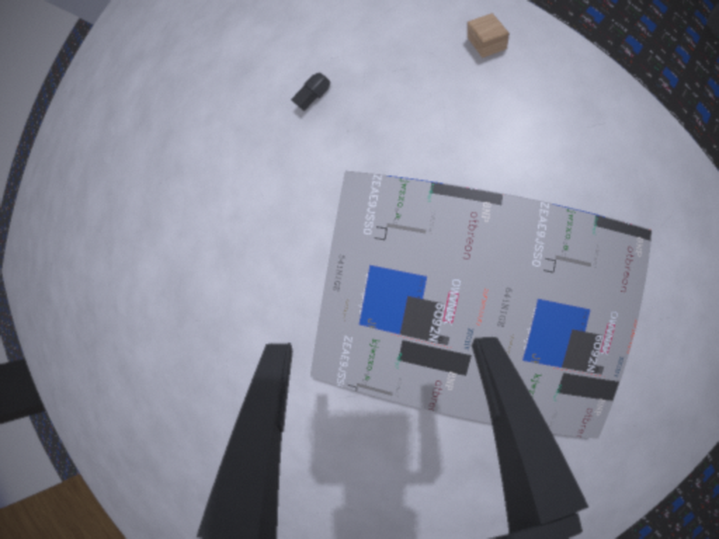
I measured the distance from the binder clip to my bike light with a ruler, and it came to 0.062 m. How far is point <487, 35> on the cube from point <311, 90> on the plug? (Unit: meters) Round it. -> 0.15 m
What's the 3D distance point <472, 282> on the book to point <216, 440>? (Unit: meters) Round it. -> 0.3 m
